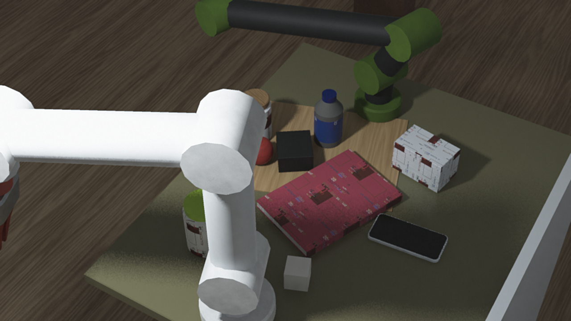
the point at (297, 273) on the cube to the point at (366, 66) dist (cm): 49
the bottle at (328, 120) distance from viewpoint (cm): 170.5
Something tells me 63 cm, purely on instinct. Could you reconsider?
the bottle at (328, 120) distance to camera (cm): 170.5
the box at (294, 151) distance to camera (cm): 169.7
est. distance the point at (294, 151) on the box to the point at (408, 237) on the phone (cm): 29.3
